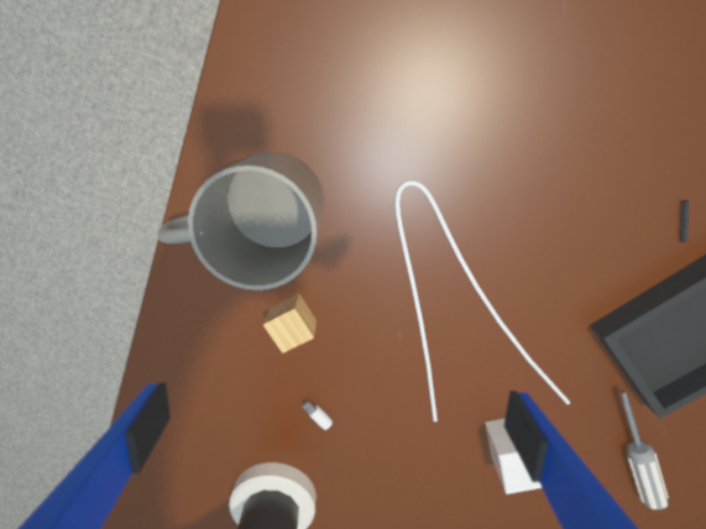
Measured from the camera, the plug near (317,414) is 420 millimeters away.
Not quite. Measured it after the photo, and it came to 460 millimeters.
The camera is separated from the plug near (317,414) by 460 millimeters.
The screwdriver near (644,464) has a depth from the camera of 468 millimeters.
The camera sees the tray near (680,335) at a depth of 438 millimeters.
